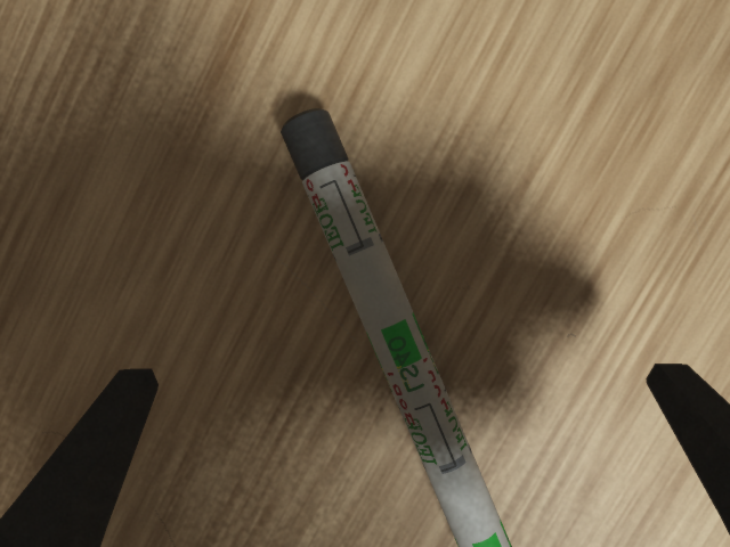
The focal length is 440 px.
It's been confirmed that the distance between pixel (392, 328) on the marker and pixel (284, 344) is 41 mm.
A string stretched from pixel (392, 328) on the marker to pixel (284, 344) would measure 41 mm.
